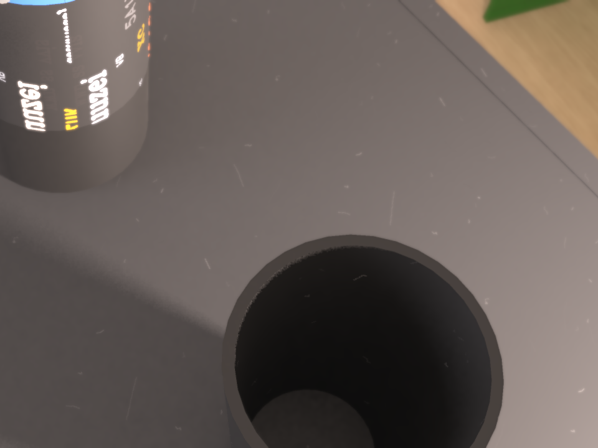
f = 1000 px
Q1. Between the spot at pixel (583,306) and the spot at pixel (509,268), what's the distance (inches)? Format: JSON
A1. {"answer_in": 1.1}

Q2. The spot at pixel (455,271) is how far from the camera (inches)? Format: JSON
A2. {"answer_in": 13.7}

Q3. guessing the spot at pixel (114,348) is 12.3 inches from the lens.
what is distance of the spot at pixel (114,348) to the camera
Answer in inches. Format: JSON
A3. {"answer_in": 12.6}

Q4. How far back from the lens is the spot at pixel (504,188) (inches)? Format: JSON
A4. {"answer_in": 14.5}

